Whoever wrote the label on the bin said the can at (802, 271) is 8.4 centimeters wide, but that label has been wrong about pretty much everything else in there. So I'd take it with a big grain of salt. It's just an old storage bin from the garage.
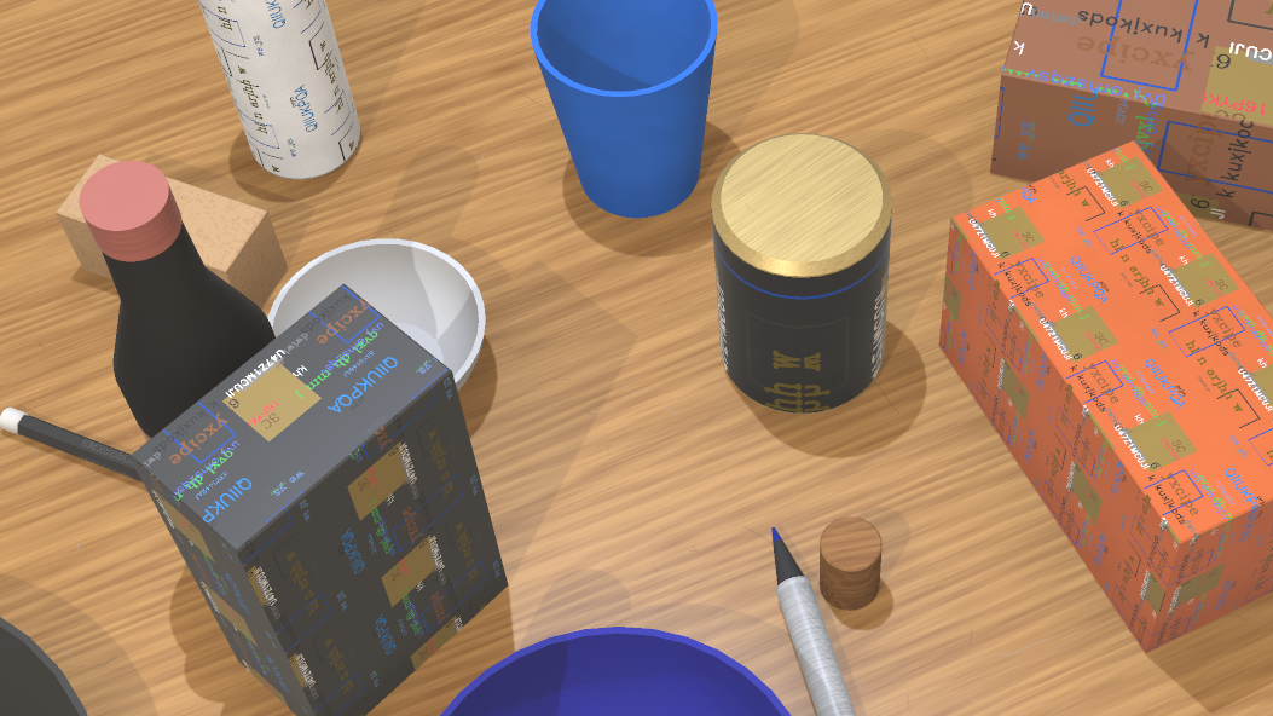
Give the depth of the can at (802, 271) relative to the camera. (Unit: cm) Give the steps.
Physical size ≈ 7.1 cm
Edge pixels: (716, 273), (887, 273)
Size in pixels = 887 - 716 = 171 px
Focal length ≈ 2100 px
Depth = focal length × physical size / size in pixels = 2100 × 7.1 / 171 = 87.2 cm
